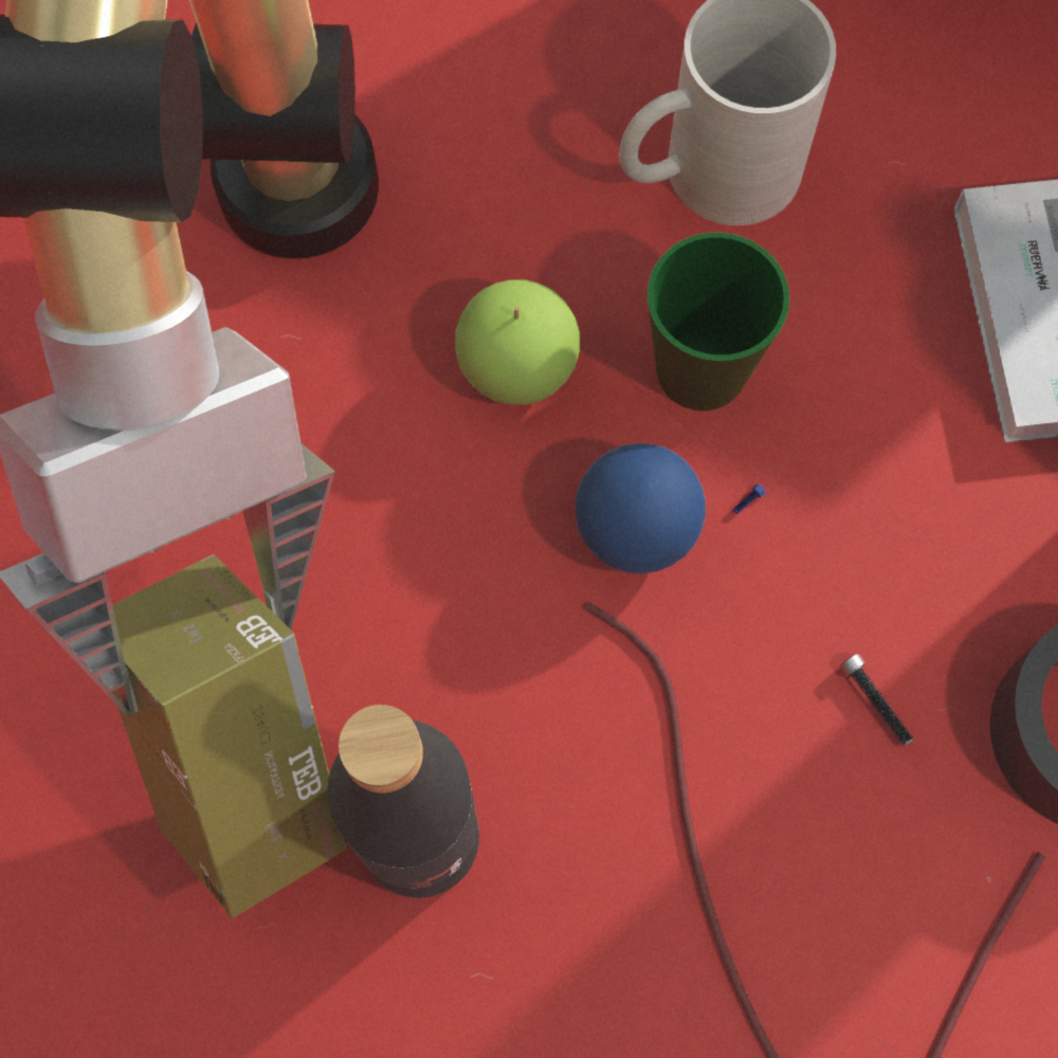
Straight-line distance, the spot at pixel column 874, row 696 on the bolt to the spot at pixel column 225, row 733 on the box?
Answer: Approx. 33.4 centimeters
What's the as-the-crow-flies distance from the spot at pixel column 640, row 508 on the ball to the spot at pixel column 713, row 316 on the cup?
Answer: Approx. 14.2 centimeters
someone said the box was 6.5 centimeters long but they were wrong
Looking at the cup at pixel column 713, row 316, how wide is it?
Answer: Approx. 6.9 centimeters
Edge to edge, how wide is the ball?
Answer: Approx. 6.4 centimeters
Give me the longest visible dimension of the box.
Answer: Approx. 15.4 centimeters
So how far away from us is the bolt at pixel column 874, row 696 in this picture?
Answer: Approx. 85.7 centimeters
